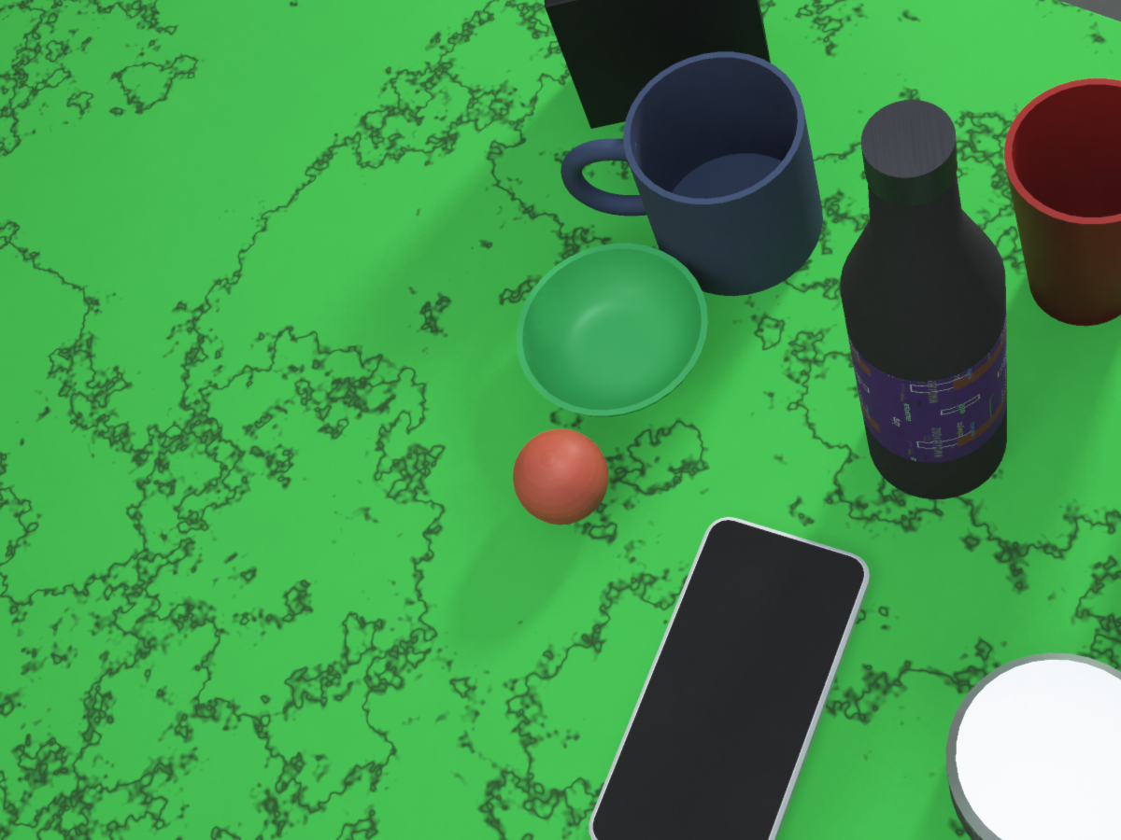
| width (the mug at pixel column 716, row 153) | 4.3 inches |
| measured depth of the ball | 29.1 inches |
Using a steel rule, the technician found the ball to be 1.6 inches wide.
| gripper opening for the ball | 1.6 inches |
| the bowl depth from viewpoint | 31.1 inches |
